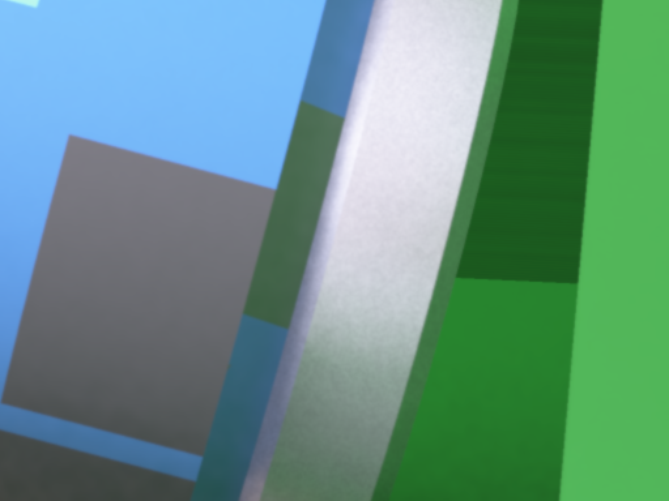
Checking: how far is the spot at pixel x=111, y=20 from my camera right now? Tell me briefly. 37.9 cm from the camera.
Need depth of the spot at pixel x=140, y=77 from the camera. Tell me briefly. Approximately 37.8 cm.
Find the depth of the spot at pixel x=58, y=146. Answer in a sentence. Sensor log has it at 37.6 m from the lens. It looks closer to 37.6 cm, so I'd double-check that 37.6 m.
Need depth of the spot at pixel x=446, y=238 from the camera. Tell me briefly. 38 cm, roughly.
